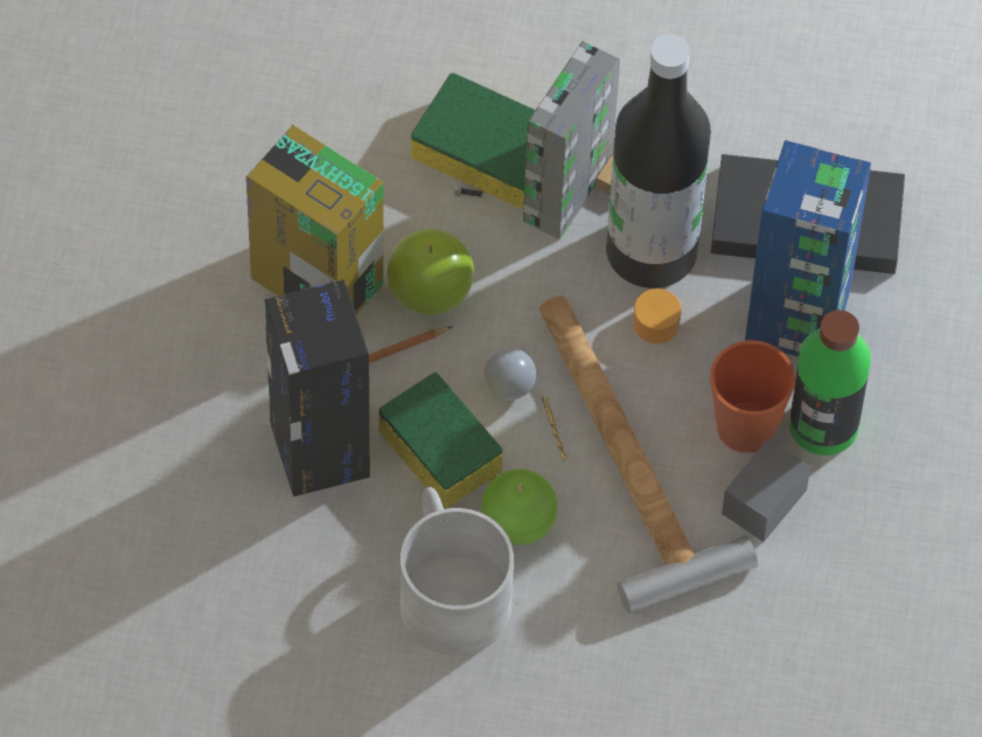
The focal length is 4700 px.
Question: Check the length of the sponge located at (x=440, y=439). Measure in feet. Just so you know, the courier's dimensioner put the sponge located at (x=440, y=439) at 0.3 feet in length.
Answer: 0.3 feet

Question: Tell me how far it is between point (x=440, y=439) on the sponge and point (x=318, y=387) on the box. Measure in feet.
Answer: 0.5 feet

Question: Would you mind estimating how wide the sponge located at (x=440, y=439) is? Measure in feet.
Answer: 0.2 feet

